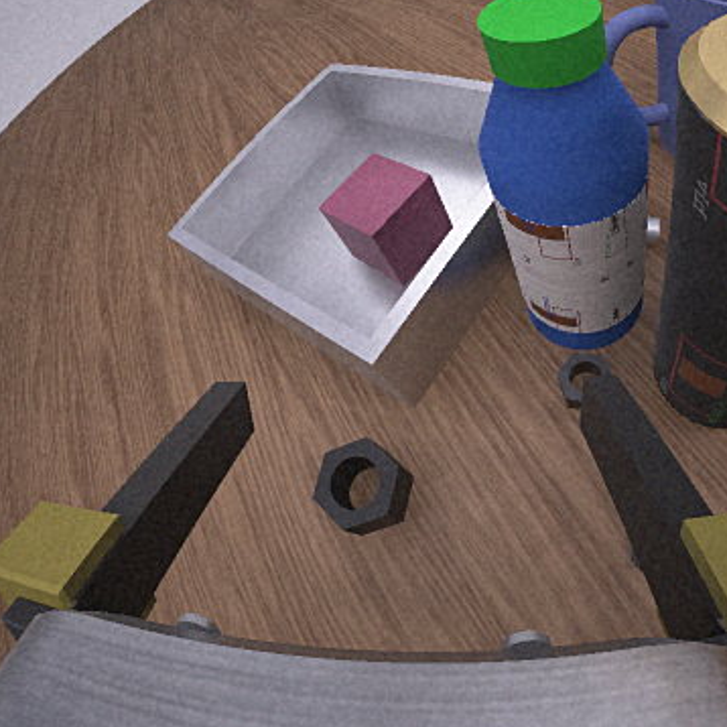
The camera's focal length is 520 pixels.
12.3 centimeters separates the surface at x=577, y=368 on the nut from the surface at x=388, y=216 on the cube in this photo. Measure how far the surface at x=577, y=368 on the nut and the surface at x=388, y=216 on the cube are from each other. 12.3 centimeters
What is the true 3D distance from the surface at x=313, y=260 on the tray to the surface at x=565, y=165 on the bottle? 21.9 centimeters
